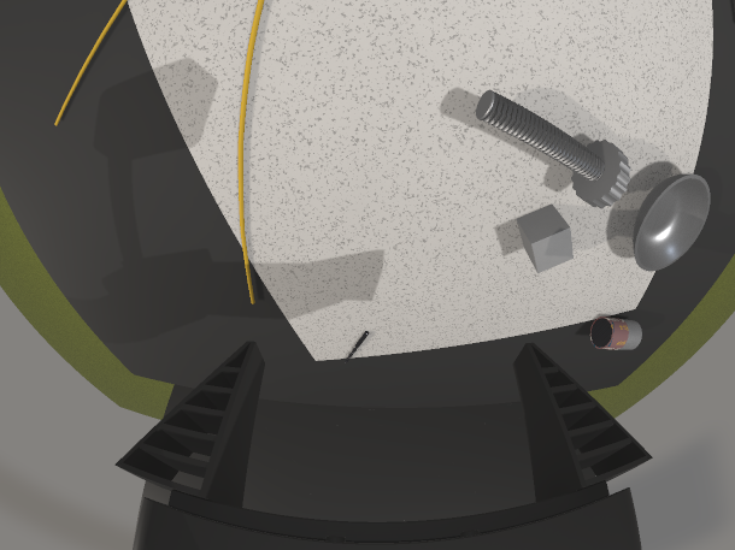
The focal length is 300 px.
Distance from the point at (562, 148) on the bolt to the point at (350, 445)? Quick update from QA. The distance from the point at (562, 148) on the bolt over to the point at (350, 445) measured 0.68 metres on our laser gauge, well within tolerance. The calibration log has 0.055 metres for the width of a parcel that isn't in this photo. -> I get 0.68 metres.
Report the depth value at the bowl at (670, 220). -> 0.205 metres.
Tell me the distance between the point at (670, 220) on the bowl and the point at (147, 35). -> It comes to 0.492 metres.
